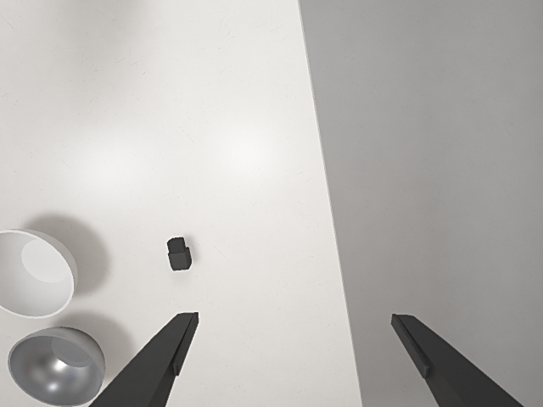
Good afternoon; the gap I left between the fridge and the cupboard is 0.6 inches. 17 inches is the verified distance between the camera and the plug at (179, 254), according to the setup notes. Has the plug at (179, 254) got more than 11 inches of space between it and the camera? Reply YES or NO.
YES.
